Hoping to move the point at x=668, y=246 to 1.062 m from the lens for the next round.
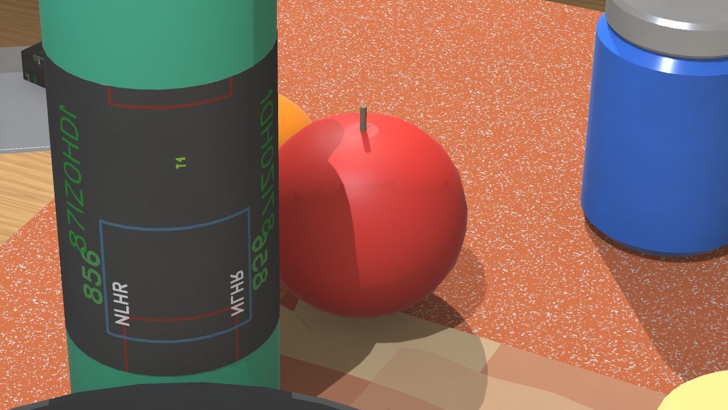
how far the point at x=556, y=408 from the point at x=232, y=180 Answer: 0.163 m
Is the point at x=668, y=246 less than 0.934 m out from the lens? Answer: yes
